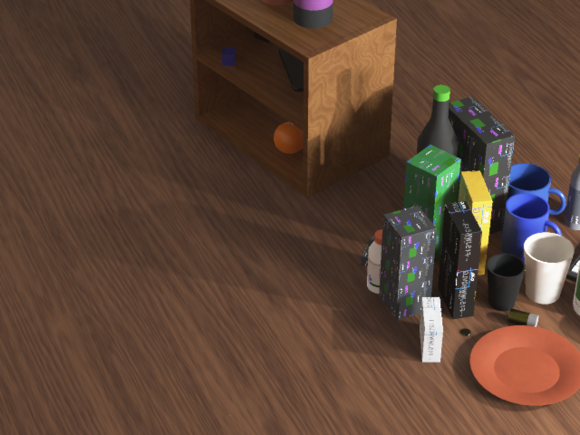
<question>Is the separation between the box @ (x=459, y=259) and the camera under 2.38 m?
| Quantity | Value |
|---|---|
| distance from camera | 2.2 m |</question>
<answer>Yes.</answer>
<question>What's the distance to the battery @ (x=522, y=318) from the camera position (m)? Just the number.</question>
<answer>2.25</answer>
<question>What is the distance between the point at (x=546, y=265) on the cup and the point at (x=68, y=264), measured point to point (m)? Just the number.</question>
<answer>0.77</answer>
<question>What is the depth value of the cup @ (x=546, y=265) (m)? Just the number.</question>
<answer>2.24</answer>
